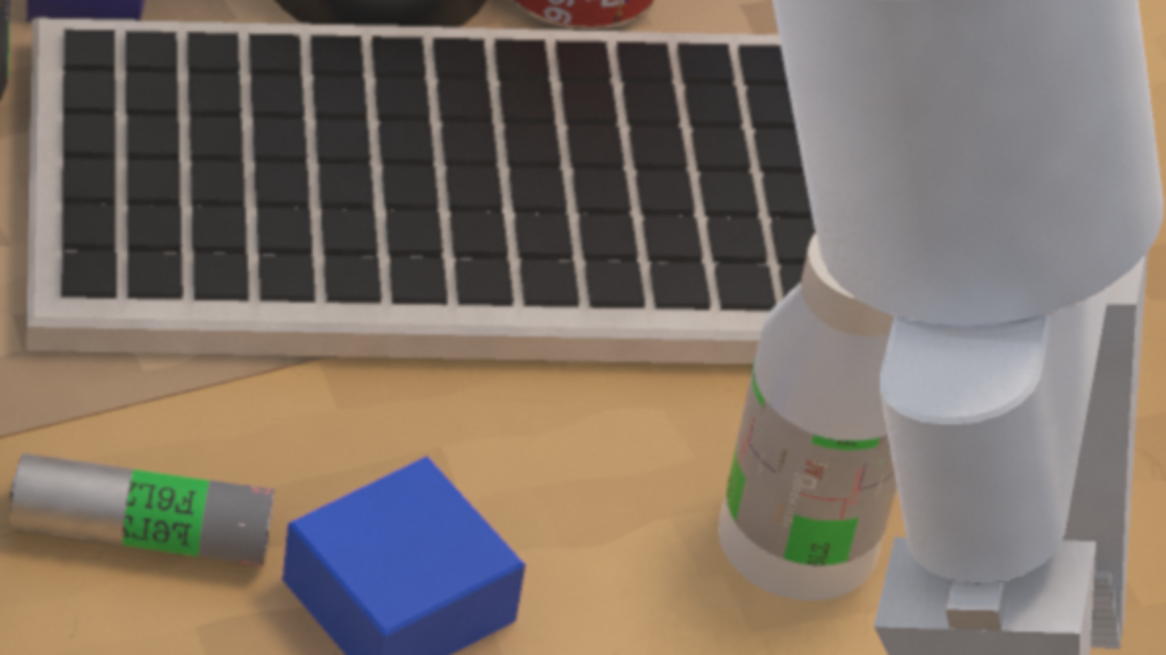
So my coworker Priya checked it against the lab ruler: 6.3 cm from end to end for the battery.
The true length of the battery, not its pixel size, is 6.3 cm.
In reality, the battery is 1.8 cm wide.
